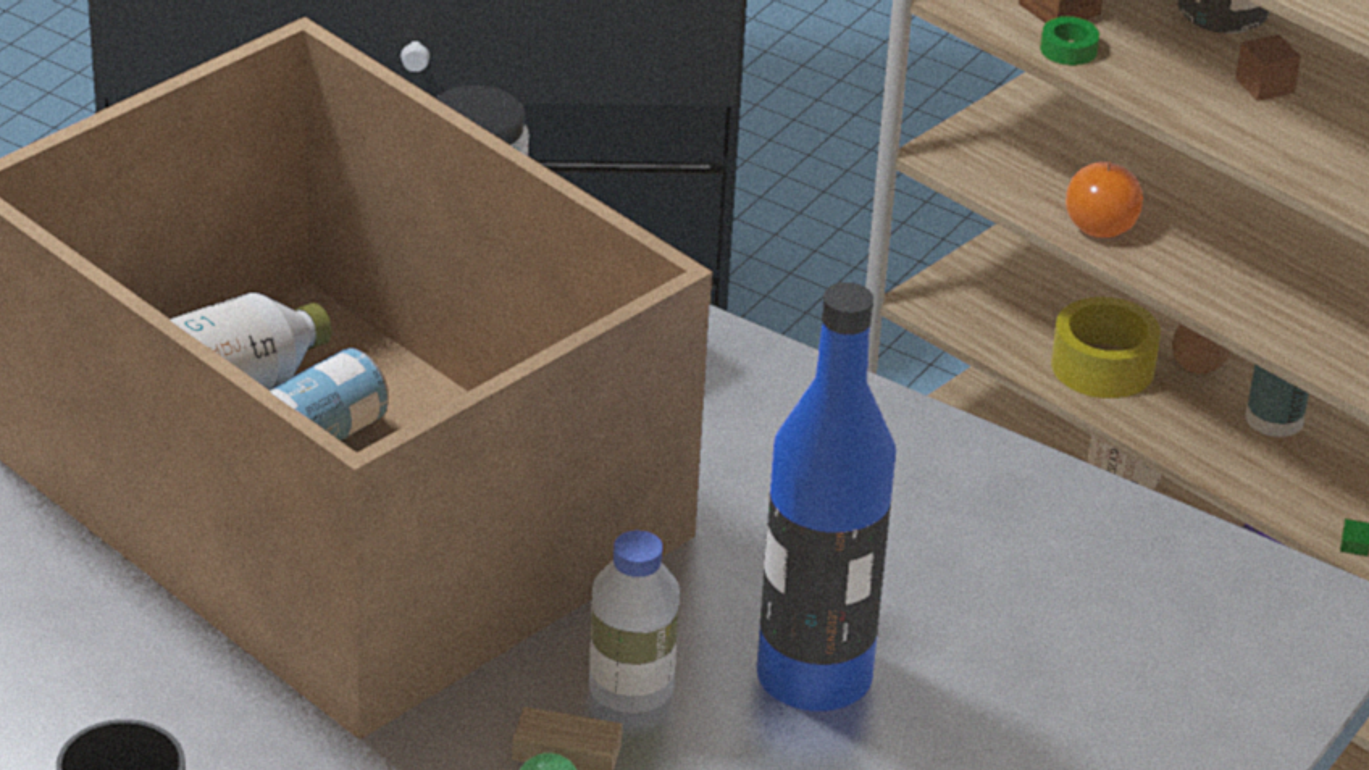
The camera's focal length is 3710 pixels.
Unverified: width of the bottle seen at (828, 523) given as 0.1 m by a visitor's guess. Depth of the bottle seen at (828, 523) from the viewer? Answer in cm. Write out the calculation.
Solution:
True size ≈ 7.3 cm
Edges: (770, 490), (889, 502)
Apparent size = √((889 − 770)² + (502 − 490)²) = 120 px
Distance = focal length × true size / apparent size = 3710 × 7.3 / 120 = 225.7 cm
